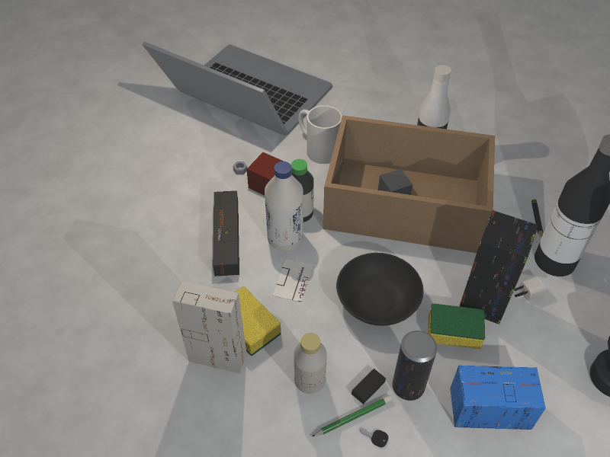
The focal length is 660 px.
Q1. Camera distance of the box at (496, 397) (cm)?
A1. 97.8

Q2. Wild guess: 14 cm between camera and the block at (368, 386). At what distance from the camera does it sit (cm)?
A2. 105.8

